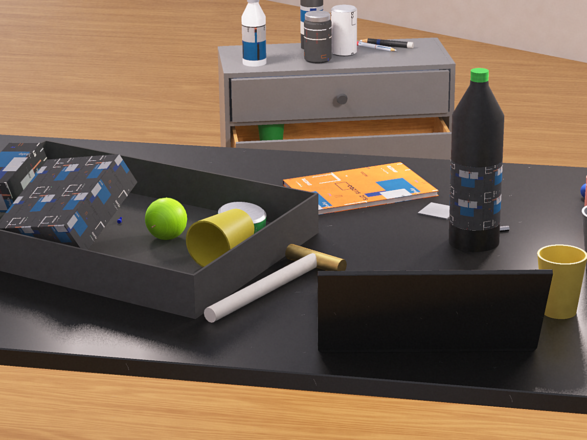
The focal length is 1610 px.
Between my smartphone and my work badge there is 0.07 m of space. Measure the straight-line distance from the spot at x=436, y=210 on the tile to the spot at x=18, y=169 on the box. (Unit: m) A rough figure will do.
0.8
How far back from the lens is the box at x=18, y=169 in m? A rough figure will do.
2.8
